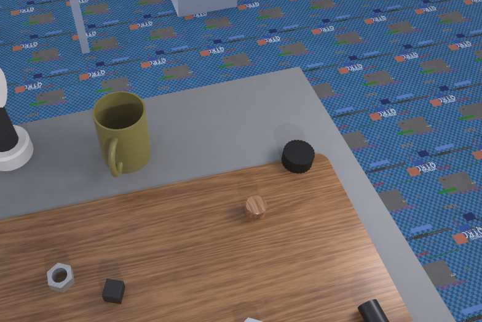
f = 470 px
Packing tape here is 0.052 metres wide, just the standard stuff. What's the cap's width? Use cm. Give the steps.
Distance ≈ 75.0 cm
Edges: (283, 153), (313, 160)
Size in pixels = √((313 - 283)² + (160 - 153)²) = 31 px
Actual size = distance × size in pixels / focal length = 75.0 × 31 / 470 = 4.9 cm
